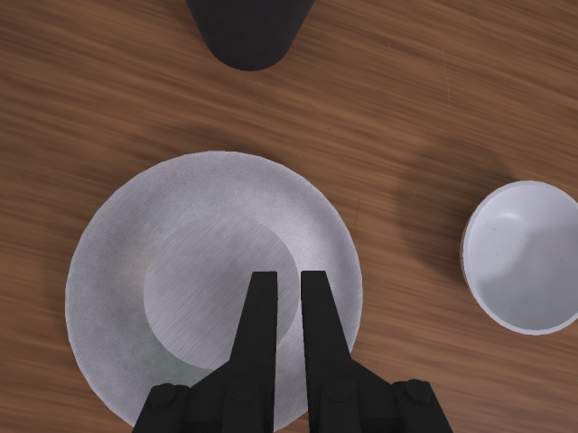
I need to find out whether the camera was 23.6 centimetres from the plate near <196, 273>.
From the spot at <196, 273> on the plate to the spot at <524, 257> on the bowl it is 23.2 centimetres.
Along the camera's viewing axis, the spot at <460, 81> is 25.1 centimetres out.
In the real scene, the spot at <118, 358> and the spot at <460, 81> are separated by 29.8 centimetres, point to point.
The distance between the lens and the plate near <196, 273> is 21.1 centimetres.
